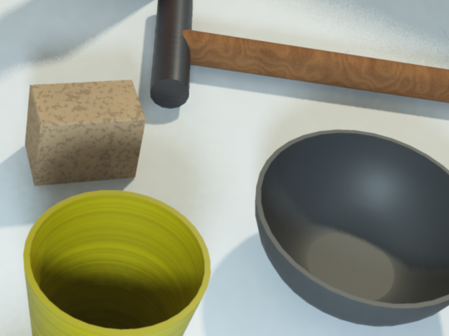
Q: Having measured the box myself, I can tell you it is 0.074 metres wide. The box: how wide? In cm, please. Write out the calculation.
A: Actual size ≈ 7.4 cm (given)
So the width is 7.4 cm.
